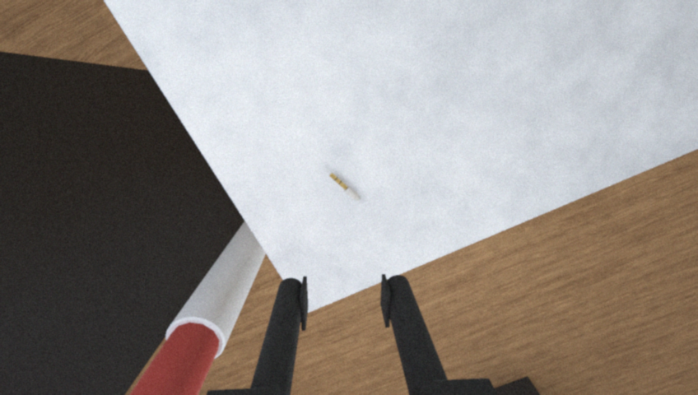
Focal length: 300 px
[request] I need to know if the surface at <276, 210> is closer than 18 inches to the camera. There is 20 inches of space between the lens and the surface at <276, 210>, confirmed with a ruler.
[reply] no
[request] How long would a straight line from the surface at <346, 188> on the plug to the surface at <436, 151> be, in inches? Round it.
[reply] 6 inches
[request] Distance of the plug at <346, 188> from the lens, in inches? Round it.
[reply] 19 inches
